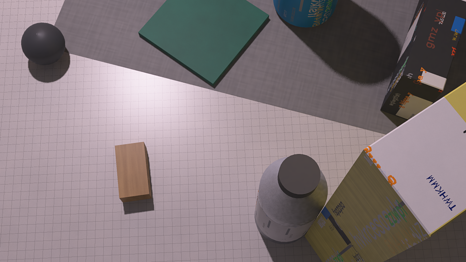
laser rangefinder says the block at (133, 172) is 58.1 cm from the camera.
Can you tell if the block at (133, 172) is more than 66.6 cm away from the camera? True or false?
False.
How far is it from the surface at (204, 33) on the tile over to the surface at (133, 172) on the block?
16.7 cm.
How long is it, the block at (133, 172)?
5.5 cm.
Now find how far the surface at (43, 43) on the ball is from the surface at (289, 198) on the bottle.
30.2 cm.
